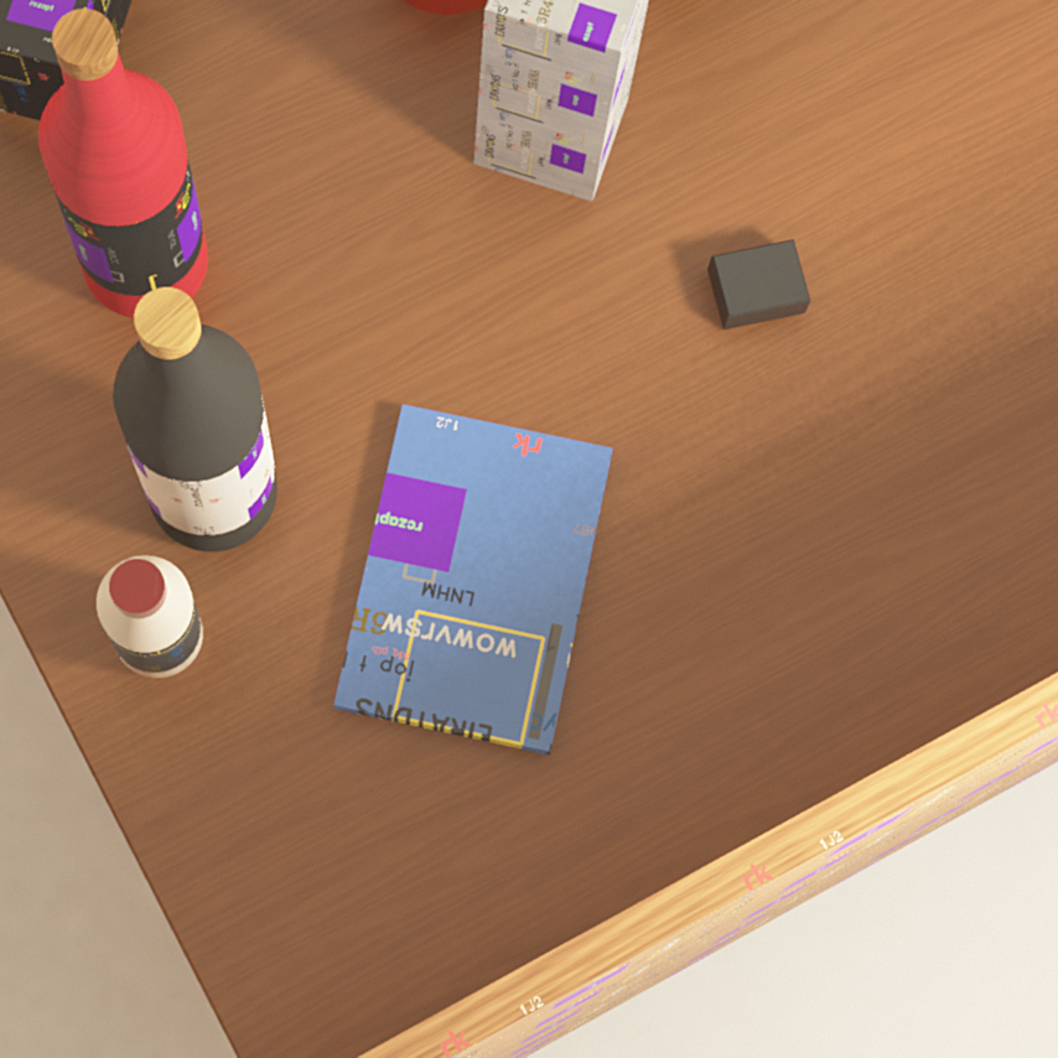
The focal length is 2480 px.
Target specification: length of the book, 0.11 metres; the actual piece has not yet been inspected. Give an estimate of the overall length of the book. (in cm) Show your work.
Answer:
Depth ≈ 143.3 cm
Edges: (441, 732), (506, 426)
Apparent span = √((506 − 441)² + (732 − 426)²) = 313 px
Physical span = depth × apparent span / focal length = 143.3 × 313 / 2480 = 18.1 cm
